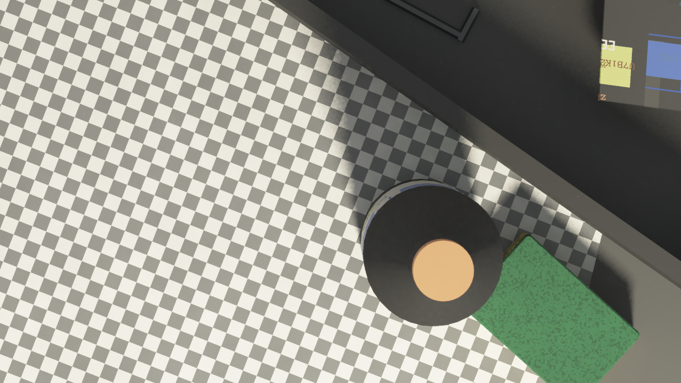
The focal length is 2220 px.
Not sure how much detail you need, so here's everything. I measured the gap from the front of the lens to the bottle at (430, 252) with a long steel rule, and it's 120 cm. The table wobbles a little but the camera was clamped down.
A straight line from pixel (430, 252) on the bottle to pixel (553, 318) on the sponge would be 31.7 cm long.
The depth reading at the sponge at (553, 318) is 149.8 cm.
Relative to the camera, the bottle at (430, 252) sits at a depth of 120 cm.
